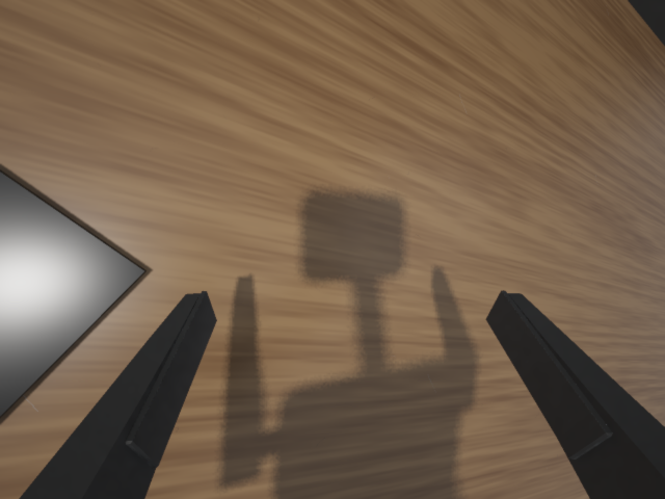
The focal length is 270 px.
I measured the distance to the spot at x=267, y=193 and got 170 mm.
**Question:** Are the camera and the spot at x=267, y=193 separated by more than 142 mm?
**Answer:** yes

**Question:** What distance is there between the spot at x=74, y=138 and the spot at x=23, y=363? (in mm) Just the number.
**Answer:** 104

